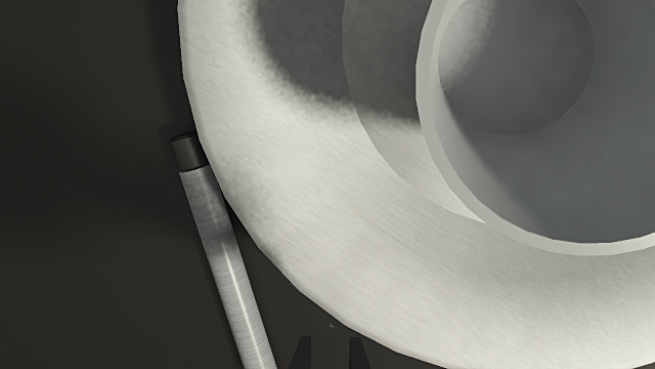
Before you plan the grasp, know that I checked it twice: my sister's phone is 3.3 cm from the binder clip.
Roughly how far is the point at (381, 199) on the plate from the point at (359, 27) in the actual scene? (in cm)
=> 6 cm
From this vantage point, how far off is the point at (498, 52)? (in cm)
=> 19.3 cm
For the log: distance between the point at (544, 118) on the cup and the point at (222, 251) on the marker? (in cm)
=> 12.2 cm
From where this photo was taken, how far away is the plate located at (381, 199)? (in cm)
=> 20.8 cm
